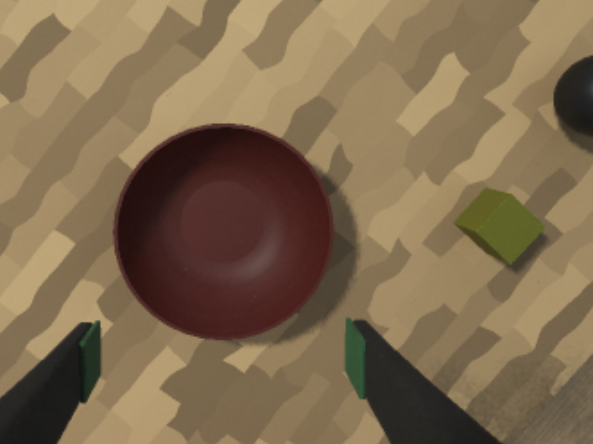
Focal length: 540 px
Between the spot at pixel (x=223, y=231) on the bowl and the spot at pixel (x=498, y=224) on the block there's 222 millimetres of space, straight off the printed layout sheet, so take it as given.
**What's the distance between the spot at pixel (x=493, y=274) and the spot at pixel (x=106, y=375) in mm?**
I get 350 millimetres.

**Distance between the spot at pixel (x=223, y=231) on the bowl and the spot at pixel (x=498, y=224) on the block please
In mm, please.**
222 millimetres, going by the figure you gave.

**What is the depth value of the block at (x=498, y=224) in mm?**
The depth is 454 millimetres.

